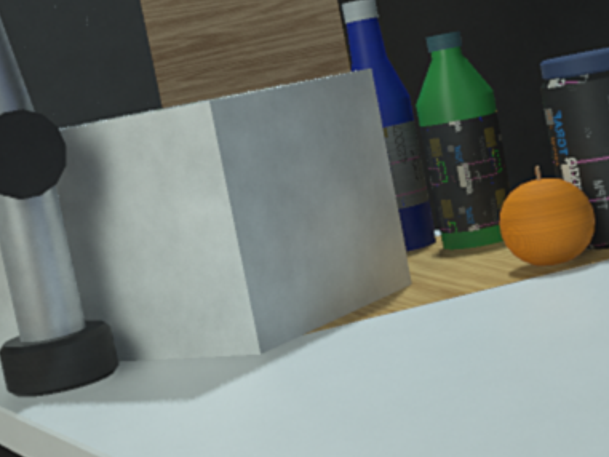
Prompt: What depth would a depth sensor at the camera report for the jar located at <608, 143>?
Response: roughly 1037 millimetres

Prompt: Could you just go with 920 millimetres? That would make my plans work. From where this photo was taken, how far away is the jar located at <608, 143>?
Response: roughly 1037 millimetres

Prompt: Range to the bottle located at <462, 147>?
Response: roughly 1189 millimetres

